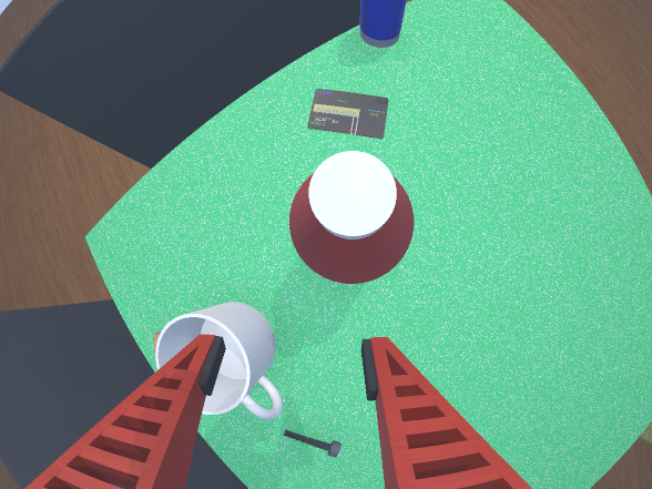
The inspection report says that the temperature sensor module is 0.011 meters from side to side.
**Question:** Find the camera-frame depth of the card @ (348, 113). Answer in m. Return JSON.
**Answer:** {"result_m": 0.337}

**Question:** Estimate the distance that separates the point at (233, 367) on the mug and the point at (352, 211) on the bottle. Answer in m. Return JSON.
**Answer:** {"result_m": 0.286}

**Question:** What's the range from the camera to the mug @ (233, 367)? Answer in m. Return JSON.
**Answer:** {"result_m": 0.324}

